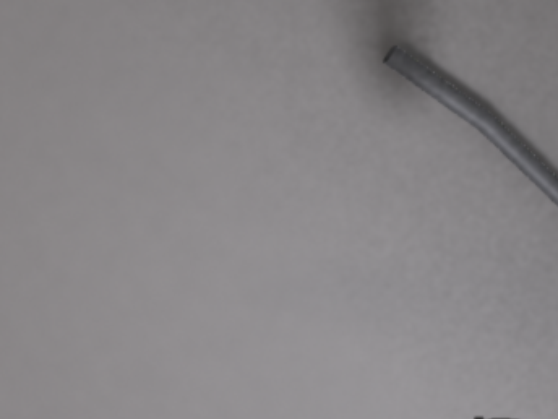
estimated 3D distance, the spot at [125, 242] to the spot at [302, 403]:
5 cm
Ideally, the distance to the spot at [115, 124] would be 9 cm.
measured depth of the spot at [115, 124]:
17 cm
